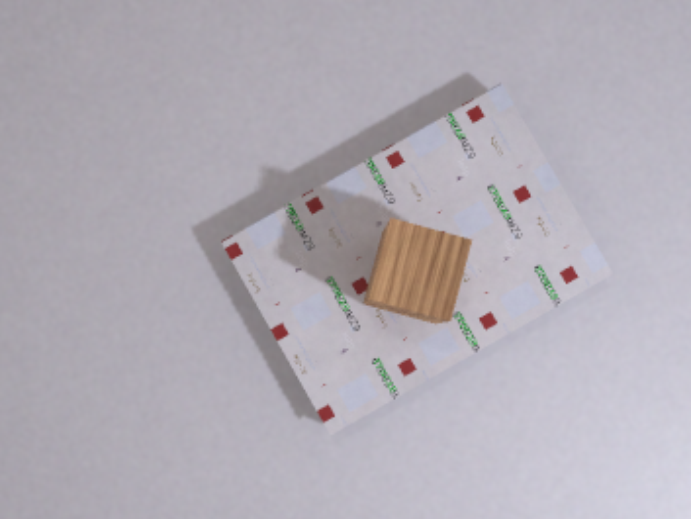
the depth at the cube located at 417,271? approx. 13.1 in
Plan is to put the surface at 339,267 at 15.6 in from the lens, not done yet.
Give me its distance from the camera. approx. 14.7 in
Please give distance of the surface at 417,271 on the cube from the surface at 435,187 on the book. approx. 2.7 in
